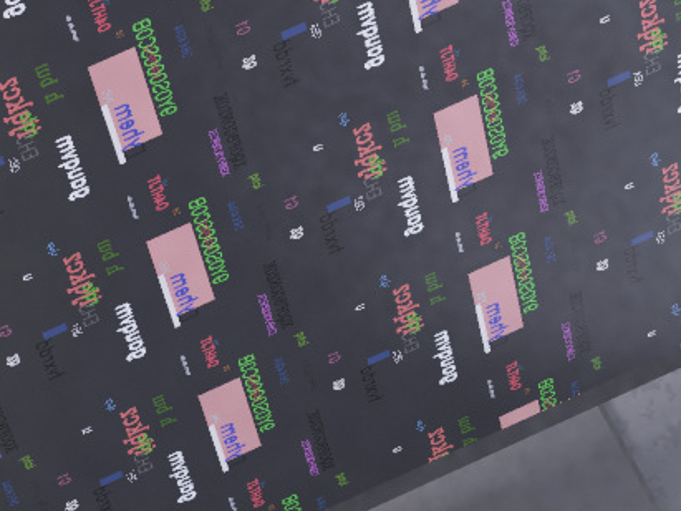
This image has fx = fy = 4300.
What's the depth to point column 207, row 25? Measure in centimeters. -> 94.2
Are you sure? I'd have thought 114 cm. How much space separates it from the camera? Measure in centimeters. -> 94.2
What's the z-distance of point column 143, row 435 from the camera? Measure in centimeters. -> 106.4
